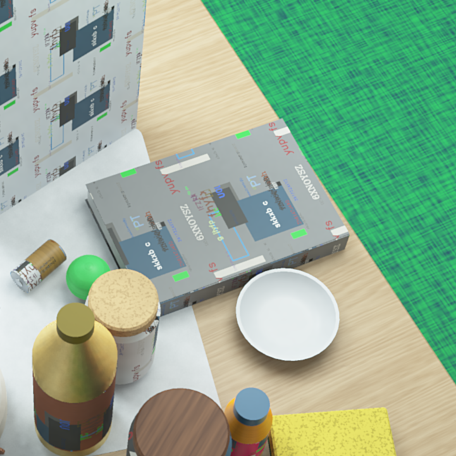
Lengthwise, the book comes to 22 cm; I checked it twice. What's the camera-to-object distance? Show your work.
Physical span = 22.0 cm (from the question)
Opposite edges: (111, 254), (317, 179)
Span in the image = √((317 - 111)² + (254 - 179)²) = 219 px
Focal length ≈ 1400 px
Depth = focal length × physical span / span in the image = 1400 × 22.0 / 219 = 140.6 cm
